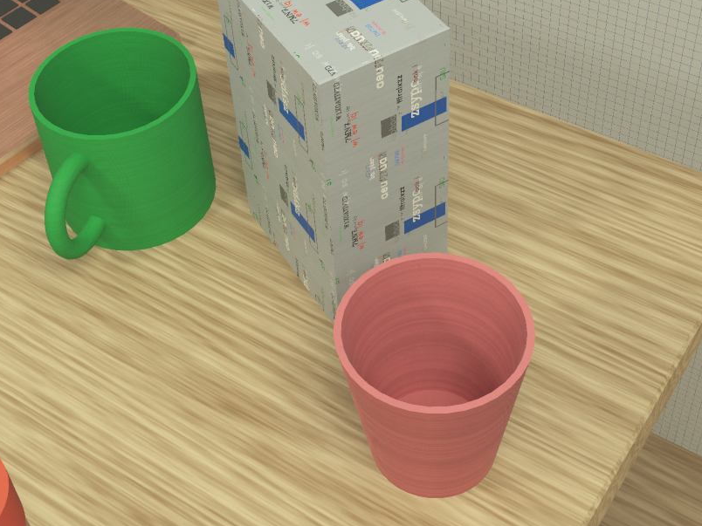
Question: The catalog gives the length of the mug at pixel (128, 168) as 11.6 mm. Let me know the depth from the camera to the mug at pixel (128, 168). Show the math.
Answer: 11.6 mm can't be right, so I'll go by the picture.
Physical span ≈ 11.6 cm
Edge pixels: (106, 30), (136, 249)
Span in pixels = √((136 − 106)² + (249 − 30)²) = 221 px
Focal length ≈ 1230 px
Distance = focal length × physical span ÷ span in pixels = 1230 × 11.6 ÷ 221 = 64.6 cm
